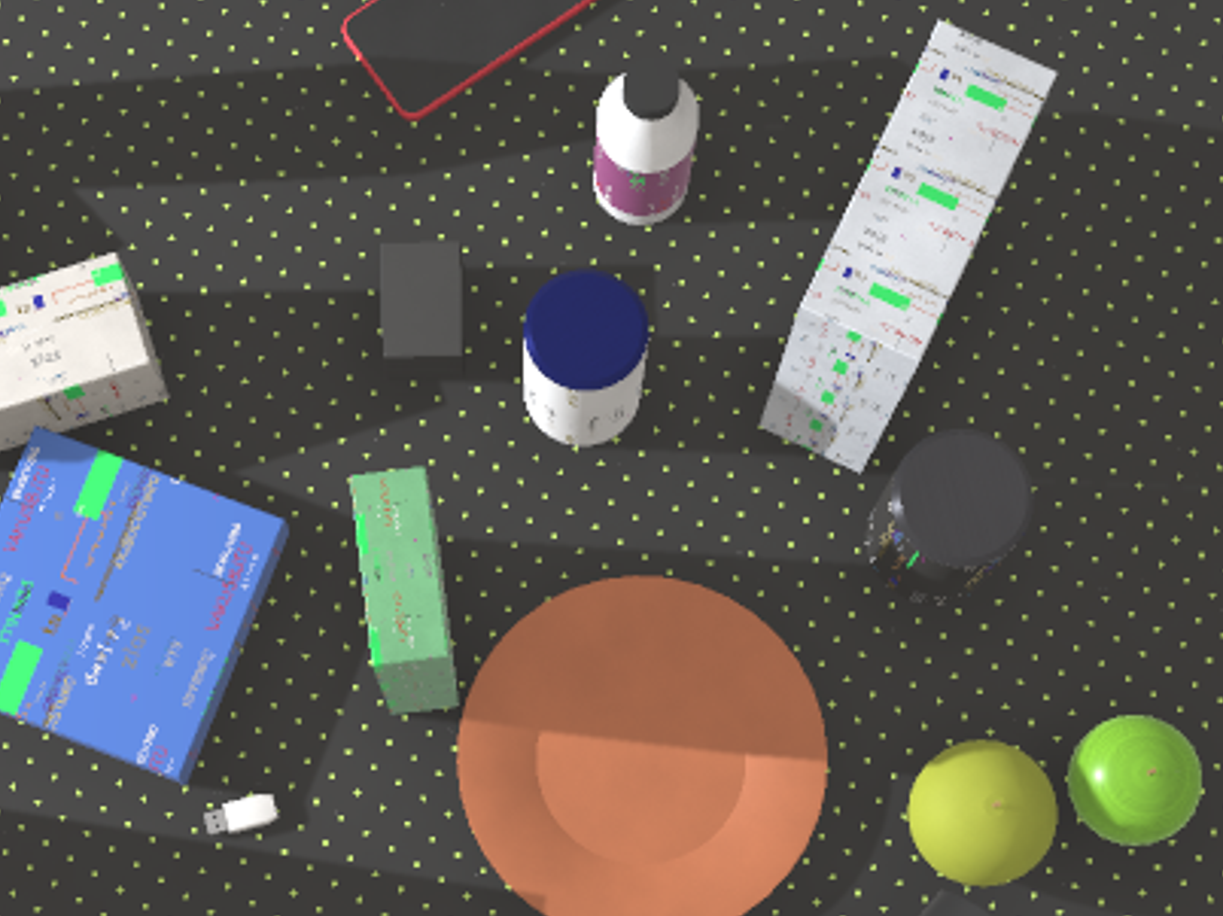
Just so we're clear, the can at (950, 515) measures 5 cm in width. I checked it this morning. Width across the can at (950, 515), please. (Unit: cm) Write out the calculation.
Actual size = 5.0 cm (your figure)
No estimate is needed, so the answer is 5.0 cm.
